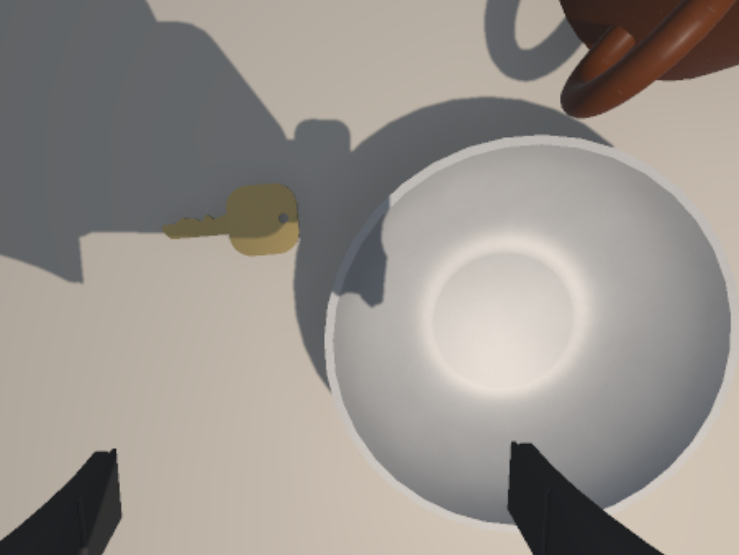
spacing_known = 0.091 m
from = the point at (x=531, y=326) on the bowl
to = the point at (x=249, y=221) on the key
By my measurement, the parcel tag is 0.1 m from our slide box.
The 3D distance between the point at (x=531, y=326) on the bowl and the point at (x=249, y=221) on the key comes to 0.091 m.
